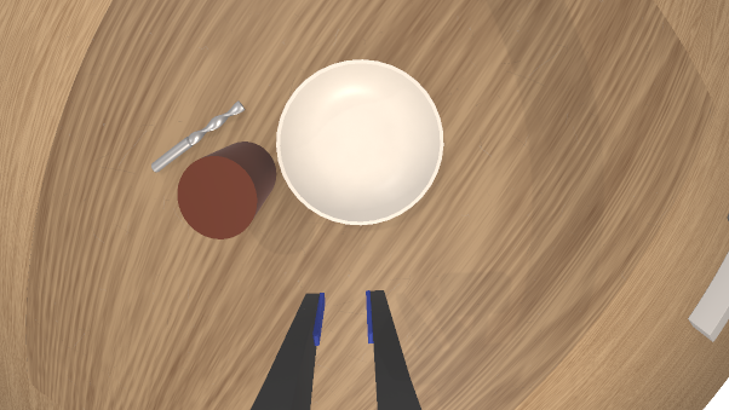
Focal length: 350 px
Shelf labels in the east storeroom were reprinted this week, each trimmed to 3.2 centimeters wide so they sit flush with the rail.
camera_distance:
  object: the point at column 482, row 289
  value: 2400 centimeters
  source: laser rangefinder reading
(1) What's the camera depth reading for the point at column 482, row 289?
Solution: Roughly 34.9 centimeters. The 2400 centimeters figure must have the wrong number or unit.
